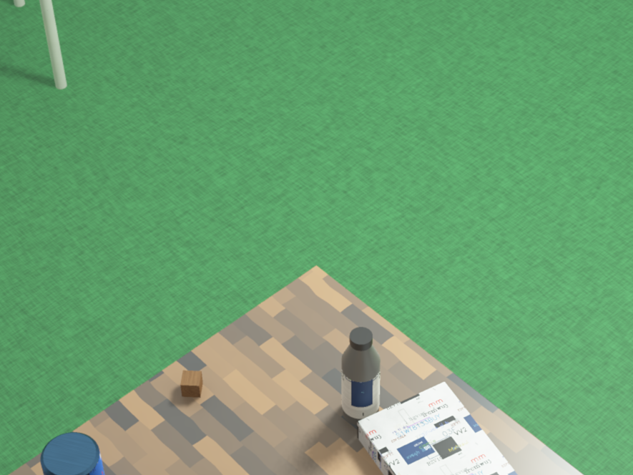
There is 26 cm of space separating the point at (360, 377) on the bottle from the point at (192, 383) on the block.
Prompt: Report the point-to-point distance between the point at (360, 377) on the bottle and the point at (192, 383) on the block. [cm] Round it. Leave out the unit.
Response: 26

